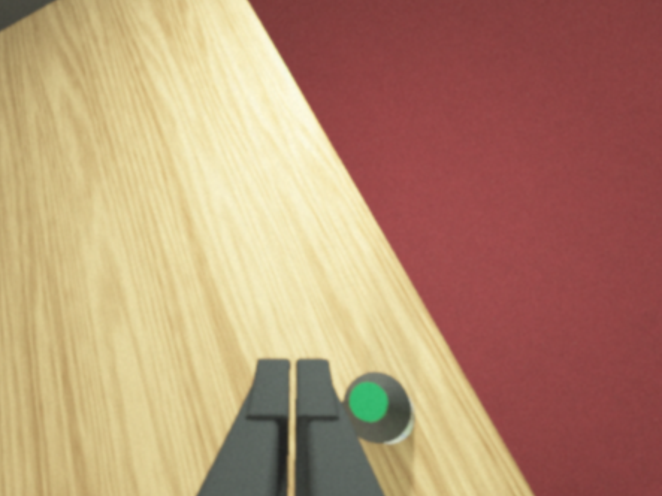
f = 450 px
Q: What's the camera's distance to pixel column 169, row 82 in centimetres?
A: 84.1 cm
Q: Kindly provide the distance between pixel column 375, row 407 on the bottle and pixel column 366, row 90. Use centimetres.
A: 167.5 cm
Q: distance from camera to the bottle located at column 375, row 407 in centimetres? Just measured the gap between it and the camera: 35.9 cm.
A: 35.9 cm
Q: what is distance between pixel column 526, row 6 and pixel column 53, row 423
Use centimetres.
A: 208.8 cm
